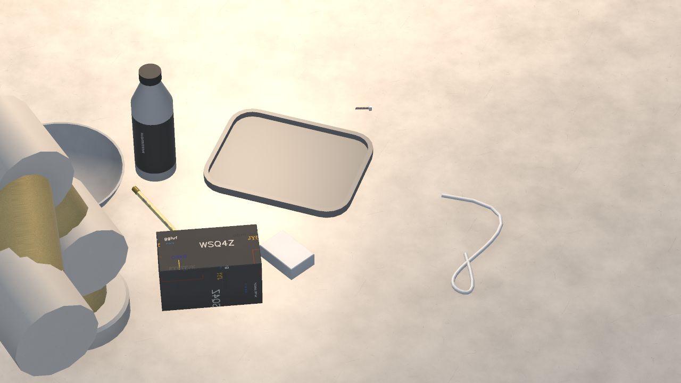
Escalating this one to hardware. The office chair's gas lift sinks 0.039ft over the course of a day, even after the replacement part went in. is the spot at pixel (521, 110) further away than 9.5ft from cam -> Yes.
